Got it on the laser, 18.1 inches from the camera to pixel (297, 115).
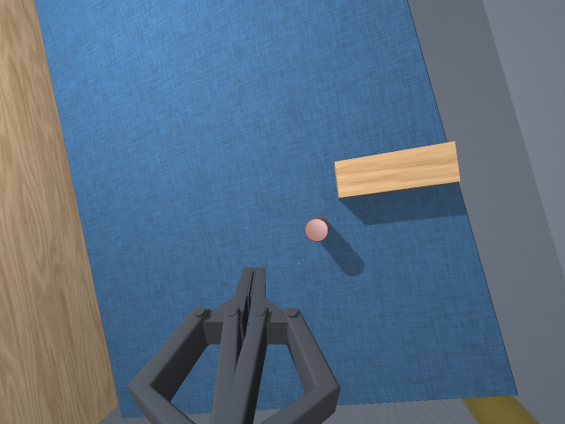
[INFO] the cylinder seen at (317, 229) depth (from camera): 14.5 inches
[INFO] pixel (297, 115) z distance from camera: 18.1 inches
